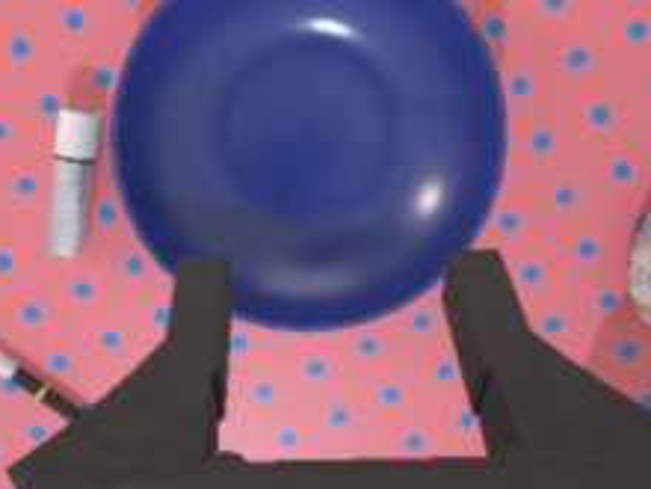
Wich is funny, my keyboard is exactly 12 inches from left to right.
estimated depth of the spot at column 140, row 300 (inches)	12
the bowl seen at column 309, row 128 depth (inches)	12
